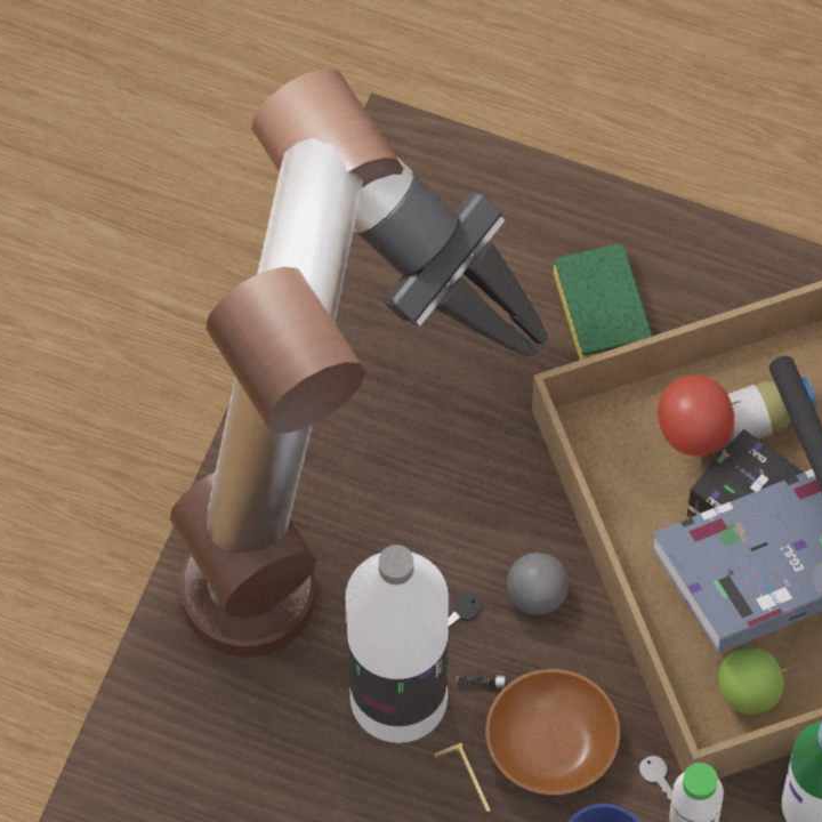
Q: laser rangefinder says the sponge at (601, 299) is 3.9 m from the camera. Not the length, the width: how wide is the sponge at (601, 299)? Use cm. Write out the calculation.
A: Depth = 390.0 cm (from the question)
Opposite edges: (565, 310), (636, 287)
Size in pixels = √((636 - 565)² + (310 - 287)²) = 75 px
Focal length ≈ 4120 px
True size = depth · size in pixels / focal length = 390.0 · 75 / 4120 = 7.1 cm
